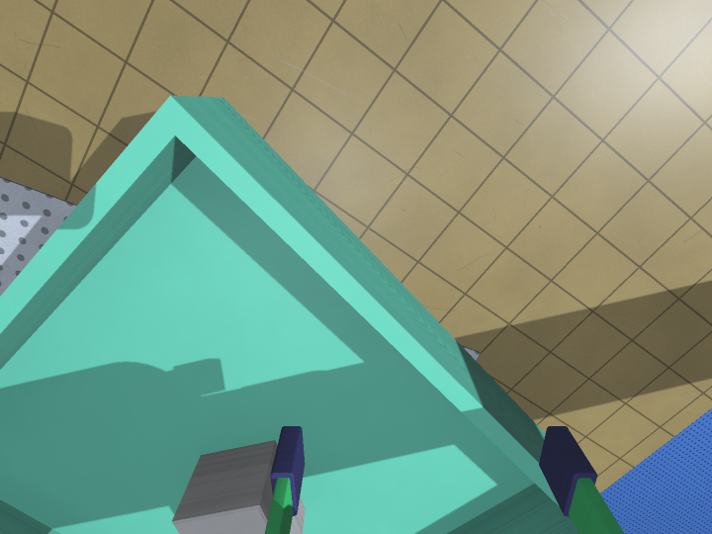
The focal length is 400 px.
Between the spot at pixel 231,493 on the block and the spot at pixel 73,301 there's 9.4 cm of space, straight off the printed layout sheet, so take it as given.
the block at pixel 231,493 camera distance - 15.4 cm.
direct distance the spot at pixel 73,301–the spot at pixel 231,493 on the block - 9.4 cm.
